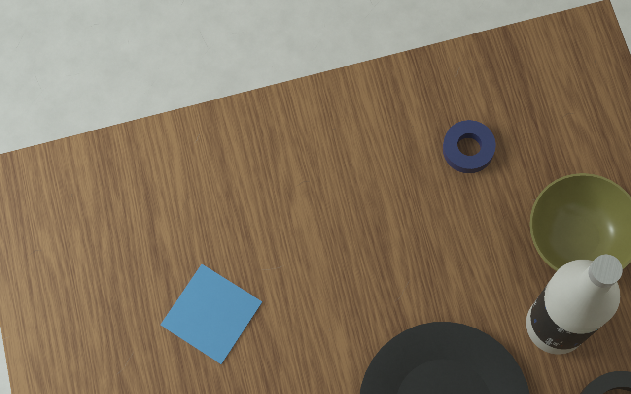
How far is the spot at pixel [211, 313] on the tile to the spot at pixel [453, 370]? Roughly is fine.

about 31 cm

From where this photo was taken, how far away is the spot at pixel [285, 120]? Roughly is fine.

about 143 cm

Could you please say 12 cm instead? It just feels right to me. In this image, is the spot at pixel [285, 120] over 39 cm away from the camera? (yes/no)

yes

